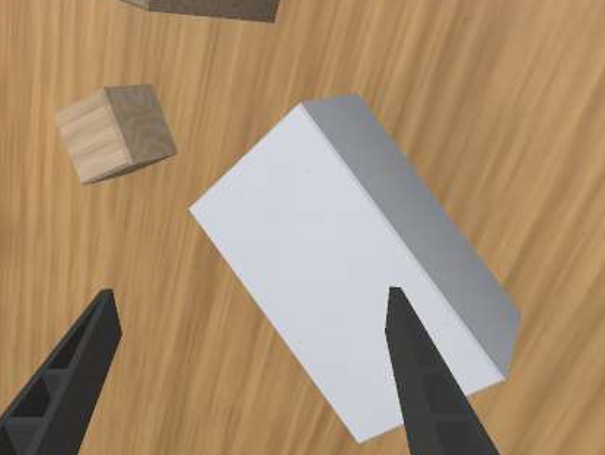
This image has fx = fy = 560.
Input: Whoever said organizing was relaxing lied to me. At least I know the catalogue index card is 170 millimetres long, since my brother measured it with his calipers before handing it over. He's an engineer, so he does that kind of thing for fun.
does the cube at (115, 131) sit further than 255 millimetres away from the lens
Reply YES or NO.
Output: NO
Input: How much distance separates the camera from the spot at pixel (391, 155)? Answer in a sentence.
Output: It's 179 millimetres away.
